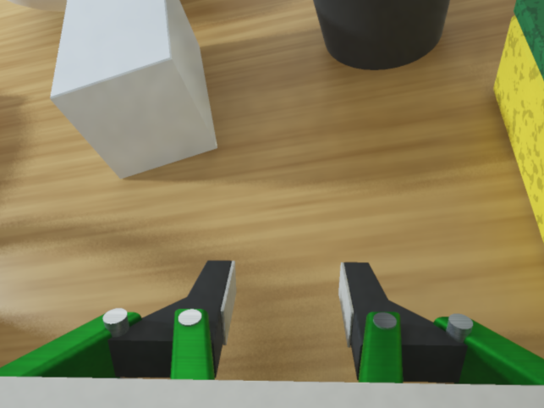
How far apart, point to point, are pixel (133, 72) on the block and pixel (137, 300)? 7.6 cm
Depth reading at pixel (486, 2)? 18.6 cm
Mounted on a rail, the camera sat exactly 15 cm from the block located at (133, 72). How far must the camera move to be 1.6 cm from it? 13.4 cm
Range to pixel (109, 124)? 16.6 cm
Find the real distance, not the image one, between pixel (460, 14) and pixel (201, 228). 16.2 cm
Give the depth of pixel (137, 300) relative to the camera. 15.5 cm
